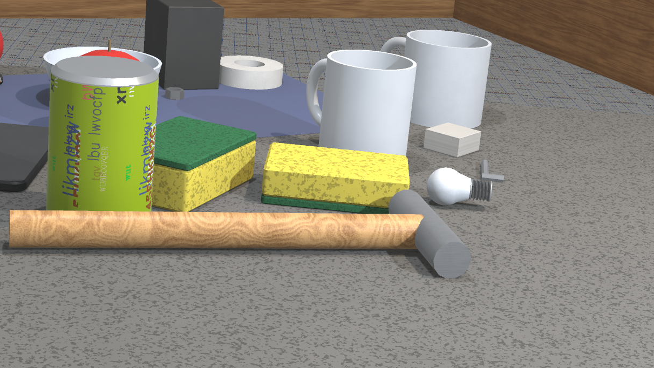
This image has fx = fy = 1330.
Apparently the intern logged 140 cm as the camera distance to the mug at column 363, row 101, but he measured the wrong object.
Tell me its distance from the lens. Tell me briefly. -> About 109.1 cm from the camera.
